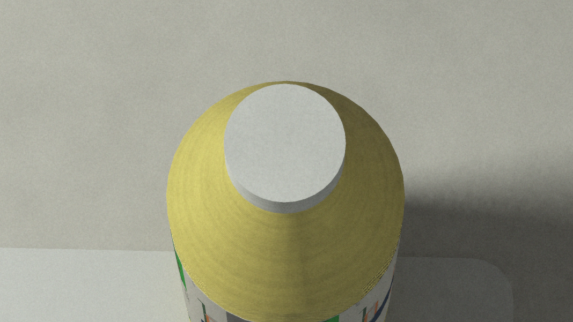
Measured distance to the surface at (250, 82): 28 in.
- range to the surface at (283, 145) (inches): 21.7
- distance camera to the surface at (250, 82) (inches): 28
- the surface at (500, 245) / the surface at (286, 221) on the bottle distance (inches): 5.7
